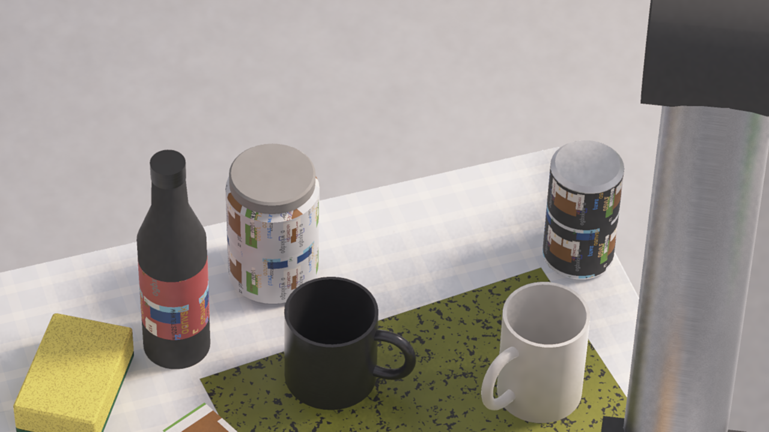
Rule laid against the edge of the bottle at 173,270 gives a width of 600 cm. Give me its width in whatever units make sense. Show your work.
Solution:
600 cm can't be right, so I'll go by the picture.
Distance from the camera ≈ 239.1 cm
Opposite edges: (137, 261), (207, 257)
Size in pixels = √((207 − 137)² + (261 − 257)²) = 70 px
Focal length ≈ 2790 px
True size = distance from the camera × size in pixels / focal length = 239.1 × 70 / 2790 = 6.0 cm
